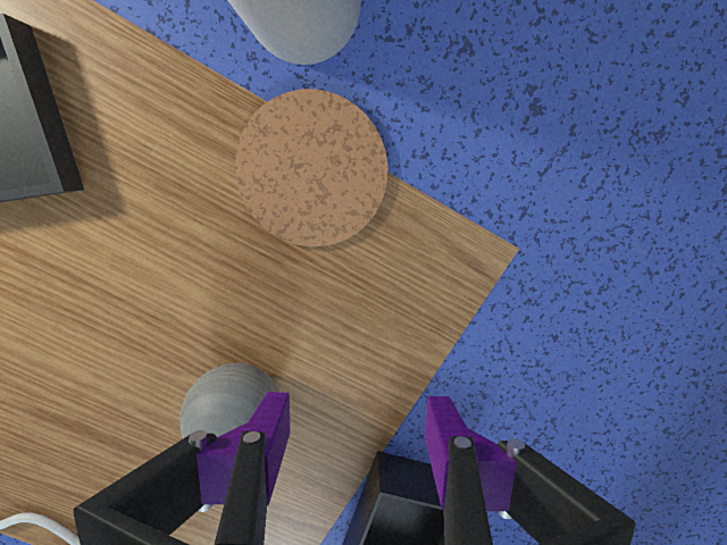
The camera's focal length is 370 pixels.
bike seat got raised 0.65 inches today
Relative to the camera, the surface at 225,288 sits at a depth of 11 inches.
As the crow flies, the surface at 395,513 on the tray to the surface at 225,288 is 9 inches.
